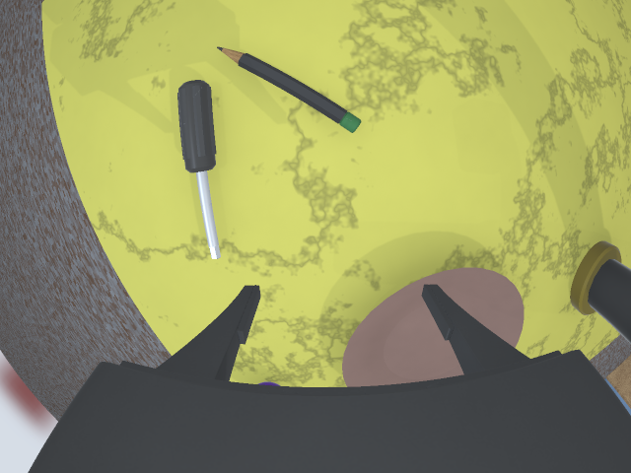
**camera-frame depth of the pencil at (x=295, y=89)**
15.3 cm

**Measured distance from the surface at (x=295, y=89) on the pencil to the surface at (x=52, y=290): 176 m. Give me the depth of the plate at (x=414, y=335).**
21.9 cm

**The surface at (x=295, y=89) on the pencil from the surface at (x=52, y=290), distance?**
That 176 m doesn't fit this picture. I'd estimate 176 cm.

